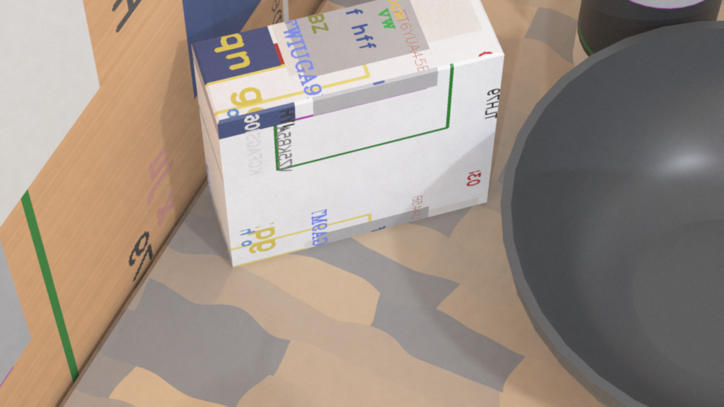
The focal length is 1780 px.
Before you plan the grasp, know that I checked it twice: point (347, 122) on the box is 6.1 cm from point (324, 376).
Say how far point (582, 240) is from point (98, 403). roughly 11.8 cm
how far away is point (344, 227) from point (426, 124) roughly 3.9 cm
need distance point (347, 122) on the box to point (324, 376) 6.1 cm
